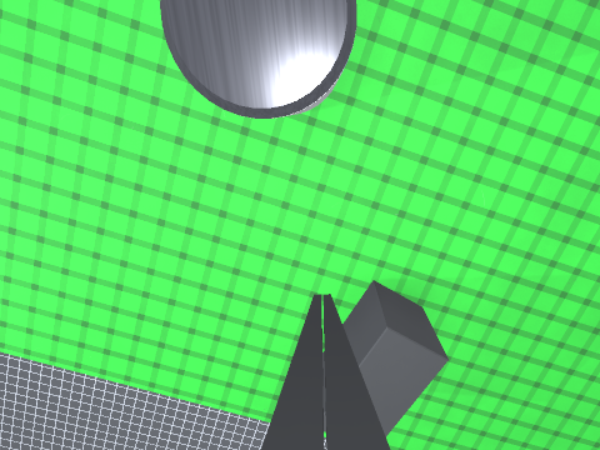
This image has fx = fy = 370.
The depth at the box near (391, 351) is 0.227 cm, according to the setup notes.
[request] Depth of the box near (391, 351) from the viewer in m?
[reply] 0.227 cm can't be right. It looks like about 0.227 m.
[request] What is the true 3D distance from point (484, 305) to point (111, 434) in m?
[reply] 1.479 m
